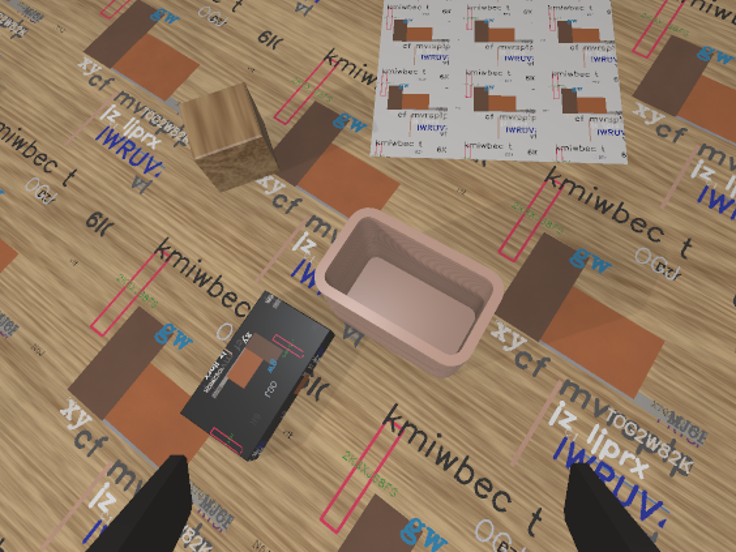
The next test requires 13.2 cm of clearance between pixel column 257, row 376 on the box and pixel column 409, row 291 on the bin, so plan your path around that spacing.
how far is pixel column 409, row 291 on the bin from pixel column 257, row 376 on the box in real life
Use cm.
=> It's about 12.5 cm.
